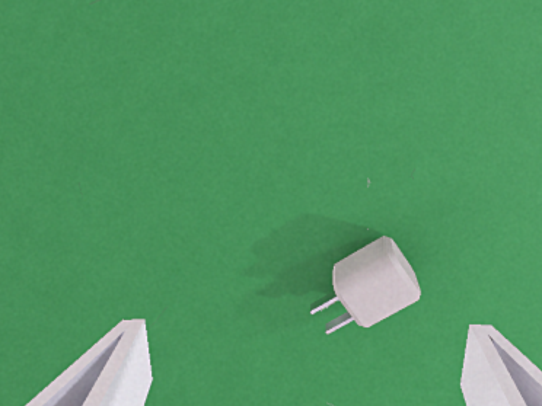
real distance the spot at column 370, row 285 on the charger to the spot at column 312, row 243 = 38 mm
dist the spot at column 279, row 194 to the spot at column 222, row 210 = 28 mm
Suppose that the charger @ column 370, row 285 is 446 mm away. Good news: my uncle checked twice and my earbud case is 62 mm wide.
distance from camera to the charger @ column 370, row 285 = 446 mm
